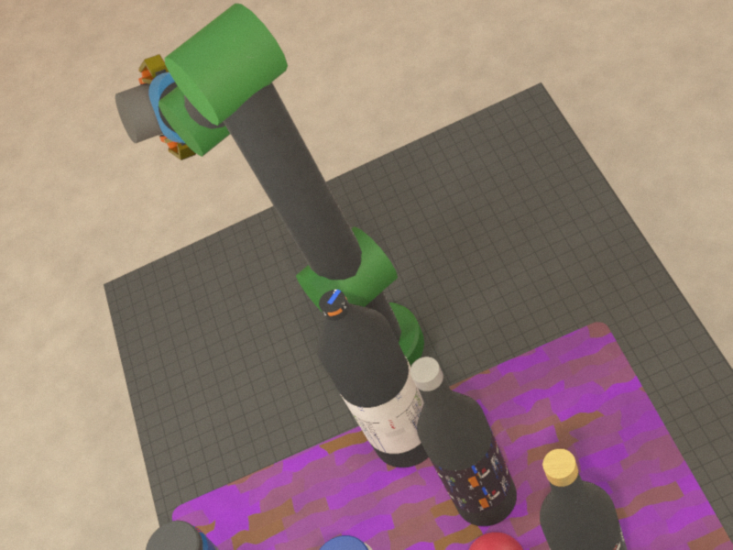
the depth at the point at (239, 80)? About 118.2 centimeters.
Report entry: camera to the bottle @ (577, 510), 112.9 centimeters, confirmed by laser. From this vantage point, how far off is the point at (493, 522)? About 139.3 centimeters.
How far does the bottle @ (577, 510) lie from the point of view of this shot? 112.9 centimeters.
